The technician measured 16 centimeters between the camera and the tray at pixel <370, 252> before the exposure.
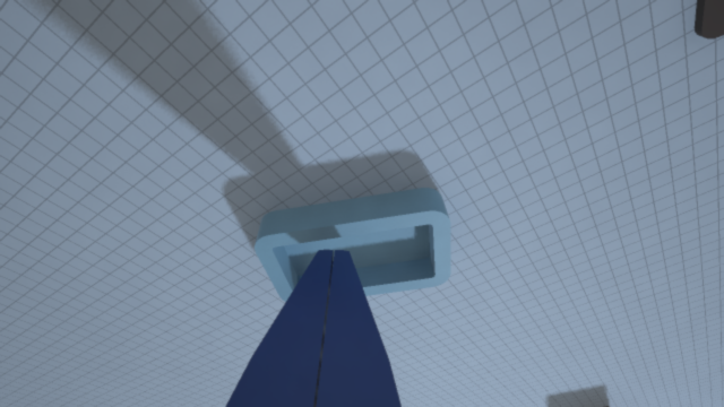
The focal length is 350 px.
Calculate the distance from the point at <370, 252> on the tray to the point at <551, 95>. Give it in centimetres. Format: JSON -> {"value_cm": 9.4}
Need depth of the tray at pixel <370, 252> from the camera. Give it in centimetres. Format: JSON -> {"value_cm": 16}
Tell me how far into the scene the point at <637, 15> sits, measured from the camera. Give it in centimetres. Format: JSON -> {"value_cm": 10.2}
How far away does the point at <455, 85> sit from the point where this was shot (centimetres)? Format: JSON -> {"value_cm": 11.4}
